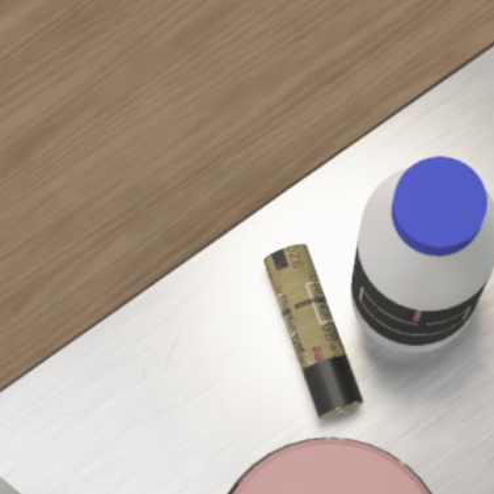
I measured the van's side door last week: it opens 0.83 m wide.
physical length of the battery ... 0.066 m
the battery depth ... 0.727 m
